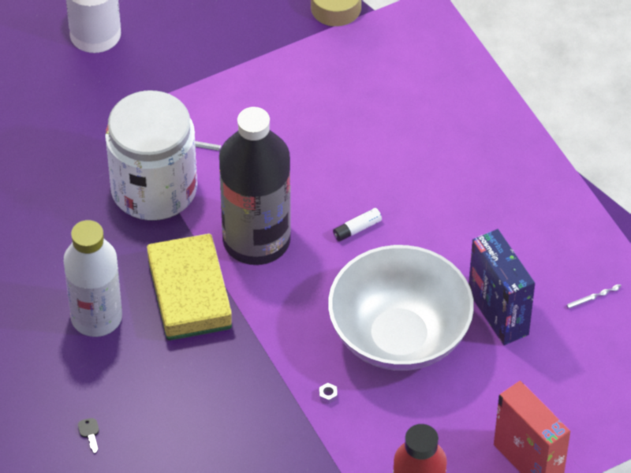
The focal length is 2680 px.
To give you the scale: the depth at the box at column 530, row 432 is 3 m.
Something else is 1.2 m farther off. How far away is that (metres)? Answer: 4.2 m
